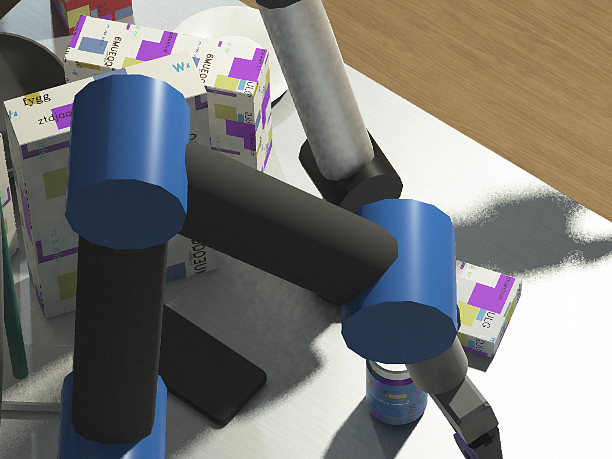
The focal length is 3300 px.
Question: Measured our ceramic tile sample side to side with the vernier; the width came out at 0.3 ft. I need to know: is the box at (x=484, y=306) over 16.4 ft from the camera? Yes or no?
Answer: no

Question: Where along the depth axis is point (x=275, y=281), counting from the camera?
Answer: 11 ft

